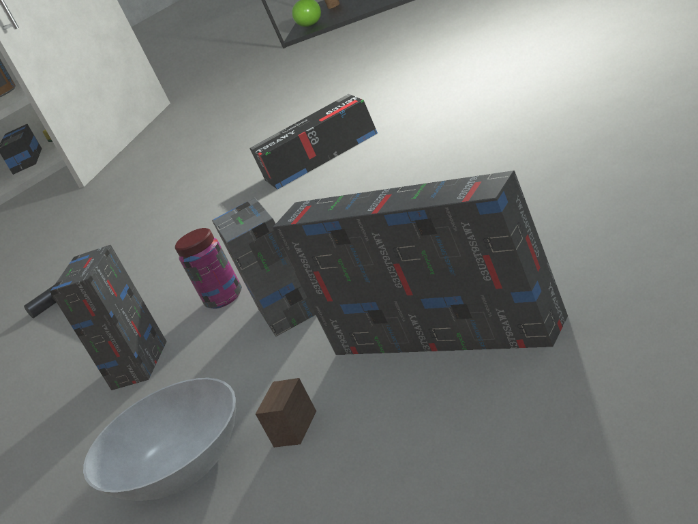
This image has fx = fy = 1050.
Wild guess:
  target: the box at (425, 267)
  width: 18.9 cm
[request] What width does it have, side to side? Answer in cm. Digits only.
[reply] 19.6
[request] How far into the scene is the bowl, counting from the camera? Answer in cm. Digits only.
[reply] 124.7
